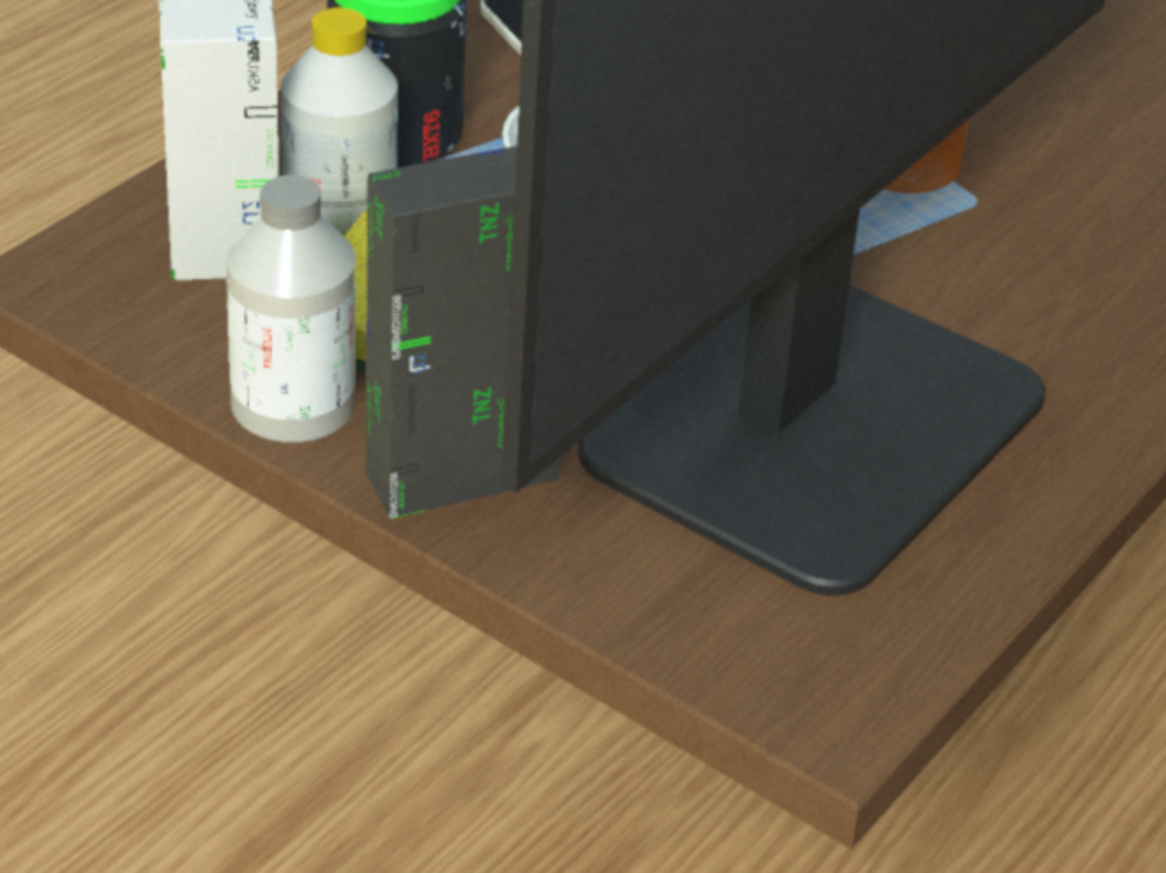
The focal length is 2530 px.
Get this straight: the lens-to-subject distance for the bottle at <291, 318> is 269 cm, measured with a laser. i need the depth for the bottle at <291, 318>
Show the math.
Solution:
Distance from the camera = 269.0 cm (your figure)
Answer: 269.0 cm
